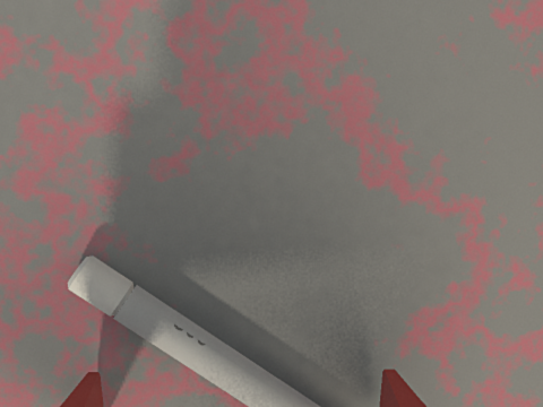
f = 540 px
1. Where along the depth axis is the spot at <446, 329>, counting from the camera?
148 mm.
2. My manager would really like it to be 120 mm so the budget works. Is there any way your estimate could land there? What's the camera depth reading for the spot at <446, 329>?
148 mm.
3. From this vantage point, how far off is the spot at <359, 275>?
143 mm.
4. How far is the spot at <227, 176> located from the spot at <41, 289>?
55 mm.
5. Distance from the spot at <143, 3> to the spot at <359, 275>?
88 mm.
